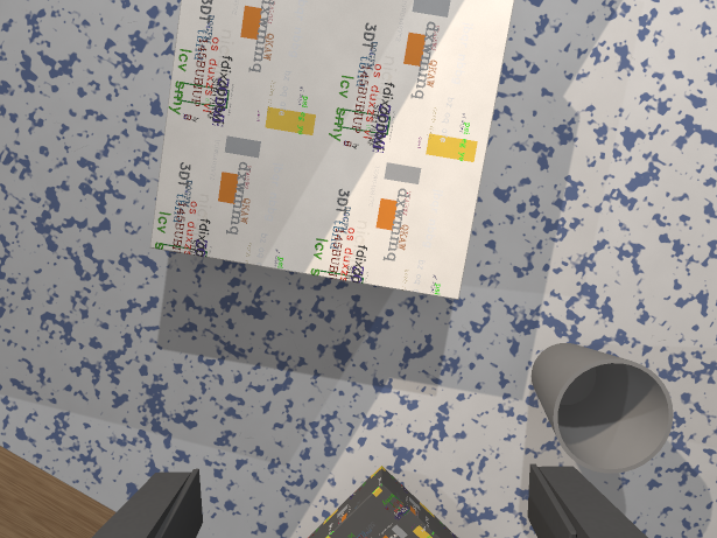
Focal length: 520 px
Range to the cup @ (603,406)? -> That's 16.6 inches.
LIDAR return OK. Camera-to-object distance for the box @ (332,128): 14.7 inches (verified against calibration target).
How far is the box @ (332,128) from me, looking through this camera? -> 14.7 inches from the camera.
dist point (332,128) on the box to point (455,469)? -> I get 13.1 inches.
